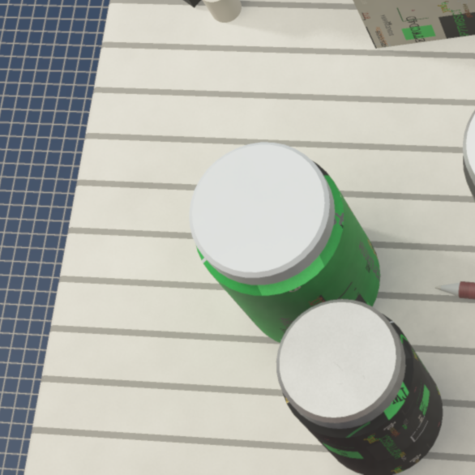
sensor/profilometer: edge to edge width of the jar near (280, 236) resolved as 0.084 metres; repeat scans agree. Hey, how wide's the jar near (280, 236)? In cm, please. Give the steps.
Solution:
Actual size ~ 8.4 cm, as given
So the width is 8.4 cm.
